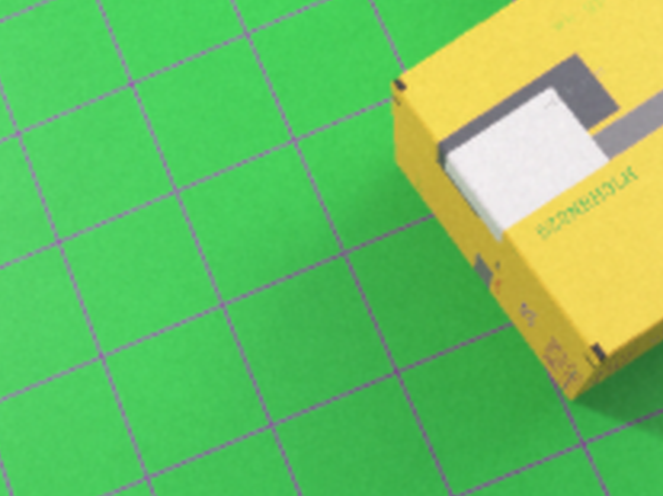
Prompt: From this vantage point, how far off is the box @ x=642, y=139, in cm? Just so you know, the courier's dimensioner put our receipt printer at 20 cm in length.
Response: 31.7

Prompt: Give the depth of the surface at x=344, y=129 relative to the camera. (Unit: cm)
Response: 39.2

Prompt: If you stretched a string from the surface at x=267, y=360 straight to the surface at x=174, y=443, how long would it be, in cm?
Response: 4.1

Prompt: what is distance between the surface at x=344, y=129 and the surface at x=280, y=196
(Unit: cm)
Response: 3.2

